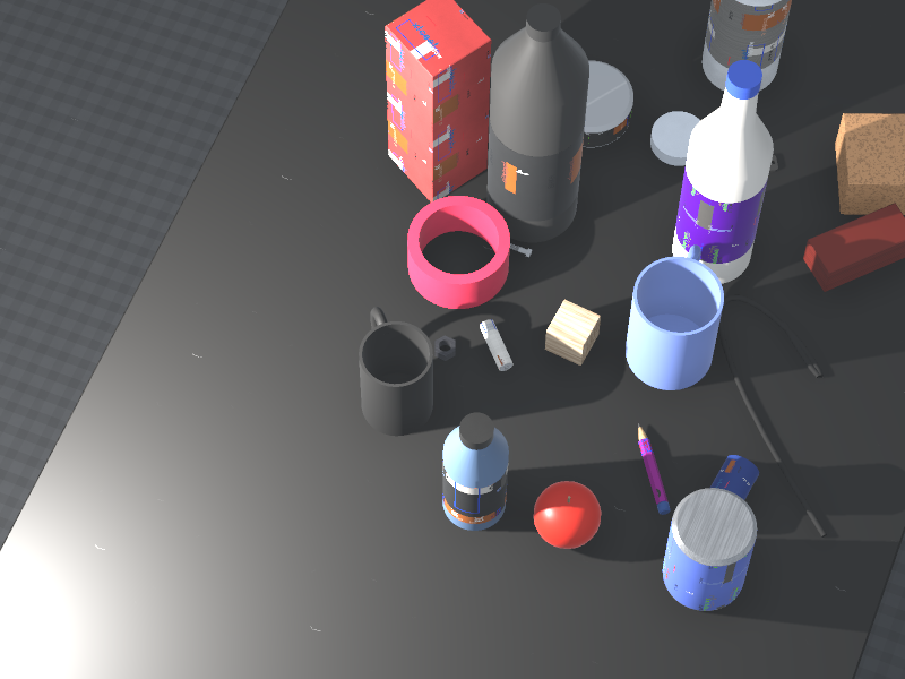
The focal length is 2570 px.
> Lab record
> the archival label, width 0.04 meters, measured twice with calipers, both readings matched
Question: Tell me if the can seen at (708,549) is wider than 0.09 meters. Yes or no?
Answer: No

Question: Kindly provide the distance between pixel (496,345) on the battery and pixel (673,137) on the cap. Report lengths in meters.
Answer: 0.29 meters

